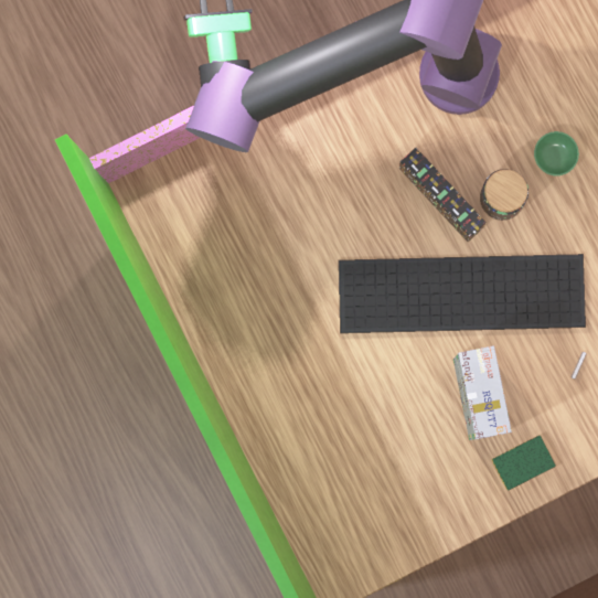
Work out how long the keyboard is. Approximately 0.43 metres
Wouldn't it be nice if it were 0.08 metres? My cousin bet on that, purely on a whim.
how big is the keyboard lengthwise Approximately 0.43 metres
